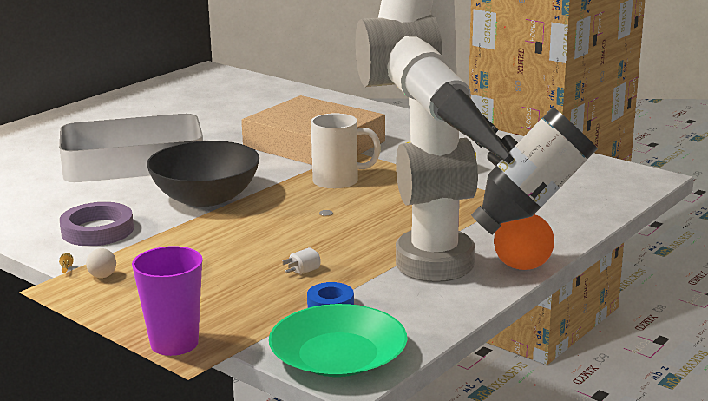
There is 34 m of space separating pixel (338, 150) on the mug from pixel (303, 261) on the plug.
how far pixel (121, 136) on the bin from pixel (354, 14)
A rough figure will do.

3.2 m

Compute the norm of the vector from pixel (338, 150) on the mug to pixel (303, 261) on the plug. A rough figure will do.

Roughly 0.3 m. The 34 m figure must have the wrong number or unit.

